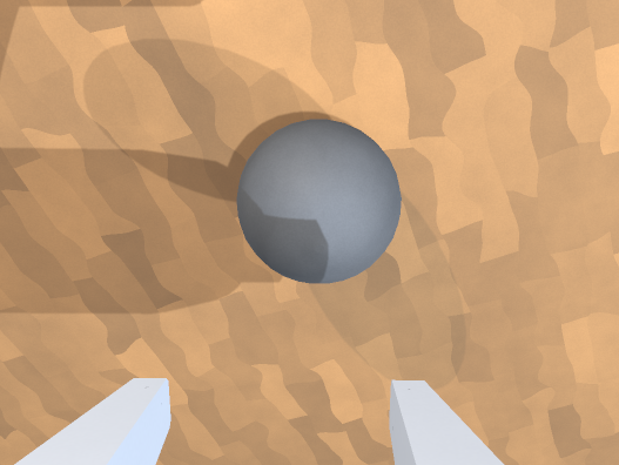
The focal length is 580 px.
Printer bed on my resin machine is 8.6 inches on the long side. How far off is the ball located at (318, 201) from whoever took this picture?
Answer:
About 8.7 inches
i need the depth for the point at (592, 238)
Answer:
About 12.2 inches
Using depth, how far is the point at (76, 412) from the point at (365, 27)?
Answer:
About 12.1 inches
